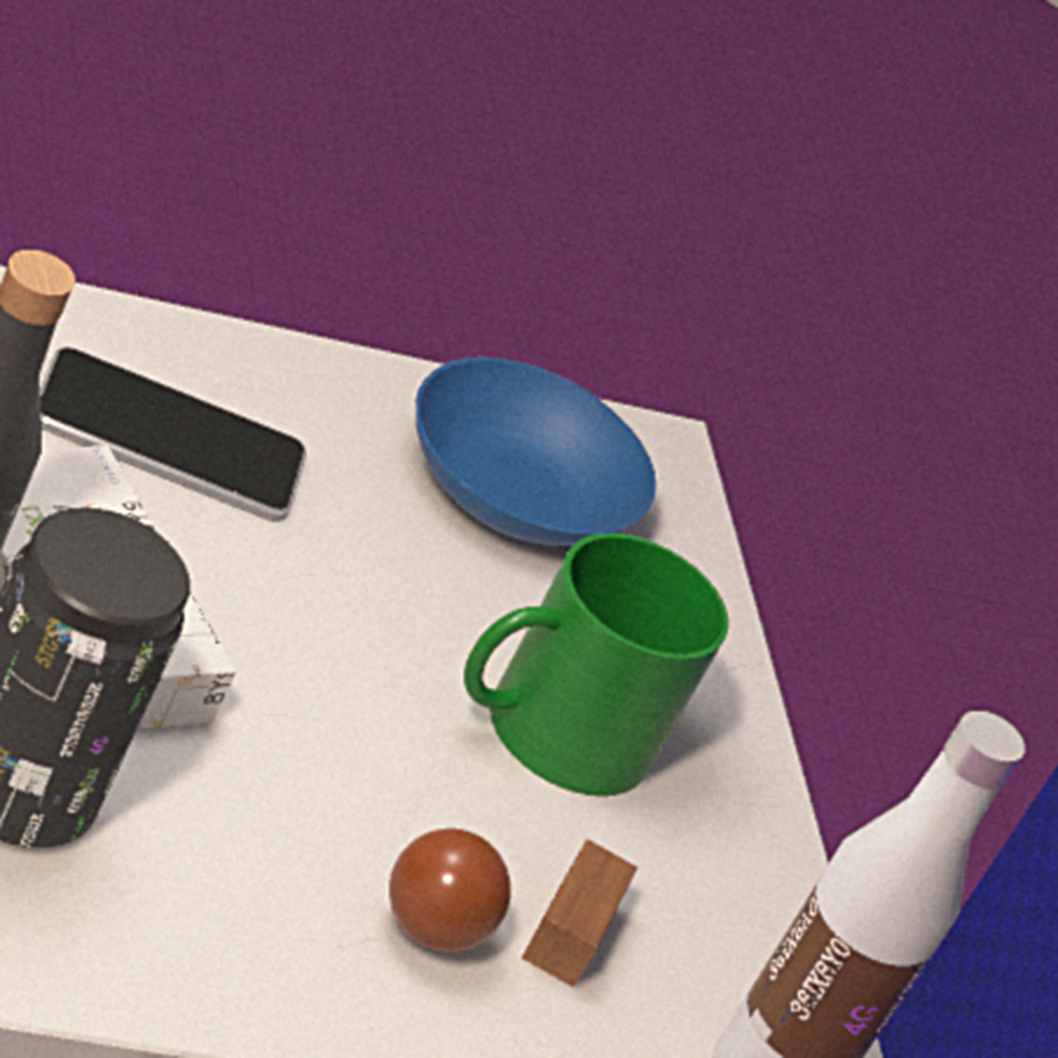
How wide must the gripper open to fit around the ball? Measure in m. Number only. 0.06
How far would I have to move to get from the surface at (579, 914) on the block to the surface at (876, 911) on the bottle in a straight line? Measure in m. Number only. 0.16
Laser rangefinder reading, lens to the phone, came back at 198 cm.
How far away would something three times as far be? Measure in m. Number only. 5.94
